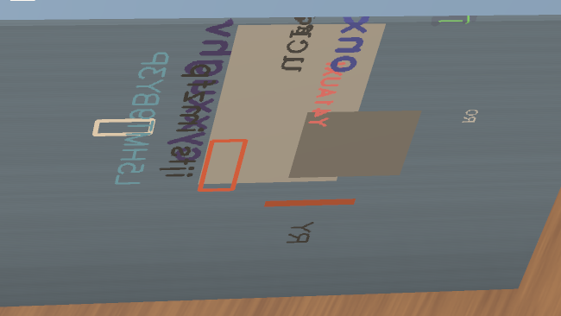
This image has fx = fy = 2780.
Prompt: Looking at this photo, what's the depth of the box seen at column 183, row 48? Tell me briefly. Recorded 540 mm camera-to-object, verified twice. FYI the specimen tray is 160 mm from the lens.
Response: It's 540 mm.

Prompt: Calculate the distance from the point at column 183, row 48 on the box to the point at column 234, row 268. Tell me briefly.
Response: Straight line: 79 mm.

